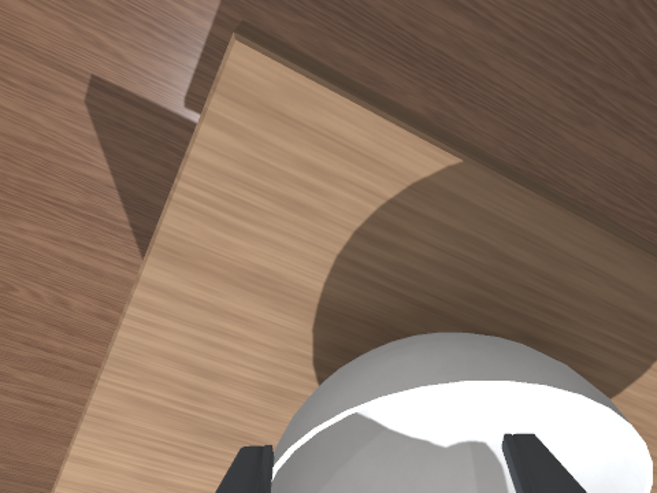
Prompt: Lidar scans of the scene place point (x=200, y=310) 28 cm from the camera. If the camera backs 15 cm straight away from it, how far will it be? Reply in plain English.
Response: Going by the figure you gave, it's 43 cm.

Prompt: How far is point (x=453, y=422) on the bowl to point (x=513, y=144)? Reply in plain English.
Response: 81.9 cm

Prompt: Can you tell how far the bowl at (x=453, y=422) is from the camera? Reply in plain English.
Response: That's 32.5 cm.

